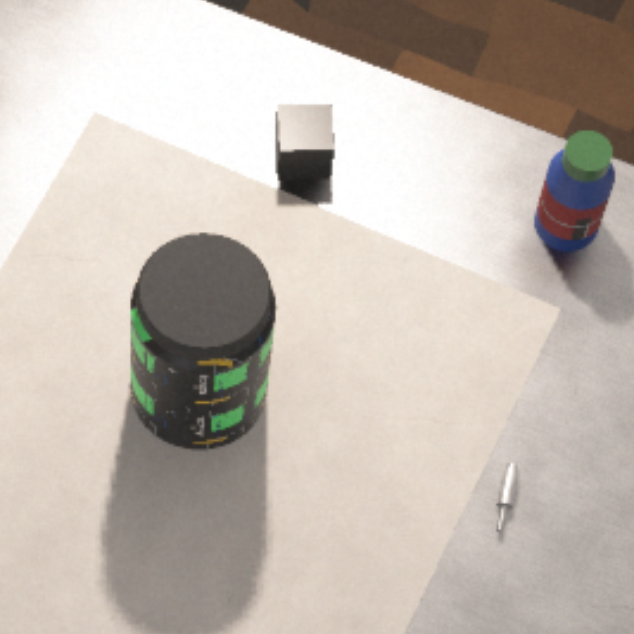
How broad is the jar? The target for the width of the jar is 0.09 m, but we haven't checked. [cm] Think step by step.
Depth: about 151.7 cm
Endpoints: (131, 341), (271, 341)
Size in the image = 271 - 131 = 140 px
Focal length: about 2550 px
Real size = depth * size in the image / focal length = 151.7 * 140 / 2550 = 8.3 cm
